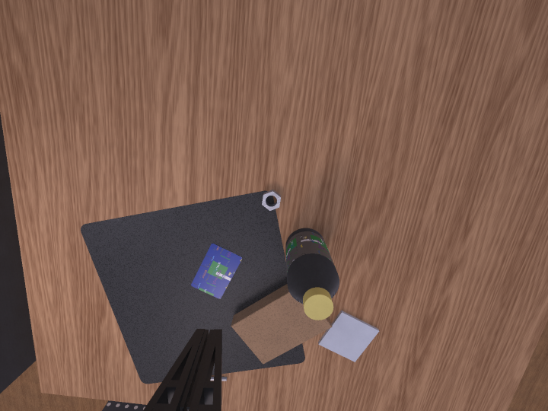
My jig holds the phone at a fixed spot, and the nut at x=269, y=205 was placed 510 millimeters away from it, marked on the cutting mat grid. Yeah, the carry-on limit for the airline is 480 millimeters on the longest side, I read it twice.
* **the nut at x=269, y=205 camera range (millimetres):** 510
